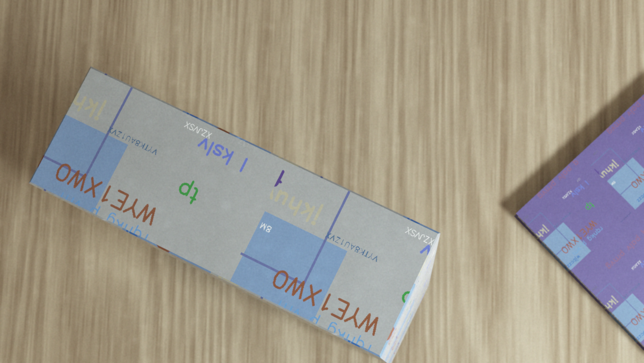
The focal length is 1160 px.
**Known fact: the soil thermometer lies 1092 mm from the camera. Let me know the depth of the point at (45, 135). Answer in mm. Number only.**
854

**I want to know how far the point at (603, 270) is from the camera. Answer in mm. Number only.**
794

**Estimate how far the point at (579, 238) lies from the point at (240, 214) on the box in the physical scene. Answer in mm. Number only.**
347

